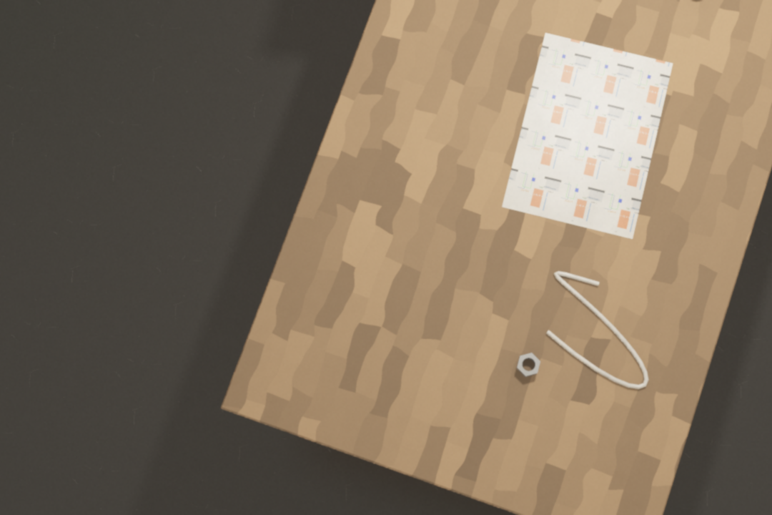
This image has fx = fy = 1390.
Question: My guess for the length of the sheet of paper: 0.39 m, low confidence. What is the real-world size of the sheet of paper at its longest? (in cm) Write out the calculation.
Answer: Depth ≈ 221.5 cm
Edge pixels: (567, 222), (609, 49)
Size in the image = √((609 - 567)² + (222 - 49)²) = 178 px
True size = depth · size in the image / focal length = 221.5 · 178 / 1390 = 28.4 cm
